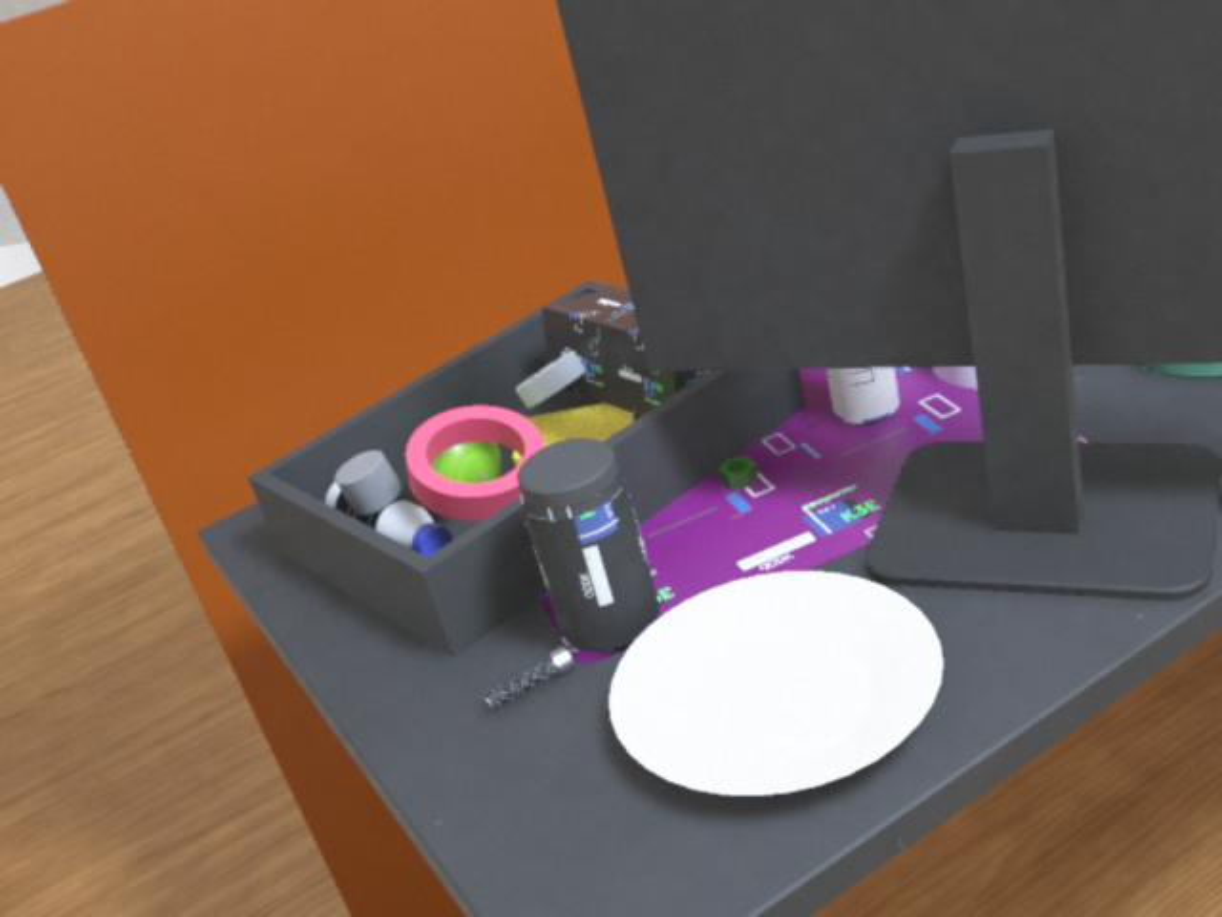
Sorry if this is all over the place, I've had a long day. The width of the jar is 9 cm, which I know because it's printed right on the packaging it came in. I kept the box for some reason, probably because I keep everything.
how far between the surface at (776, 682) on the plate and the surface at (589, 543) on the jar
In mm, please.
Measured in 3D, the distance from the surface at (776, 682) on the plate to the surface at (589, 543) on the jar is 196 millimeters.

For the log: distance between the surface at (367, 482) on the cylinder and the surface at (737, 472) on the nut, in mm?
The vector from the surface at (367, 482) on the cylinder to the surface at (737, 472) on the nut has a length of 382 millimeters.

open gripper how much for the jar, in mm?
The span of the jar from edge to edge is 90 millimeters.

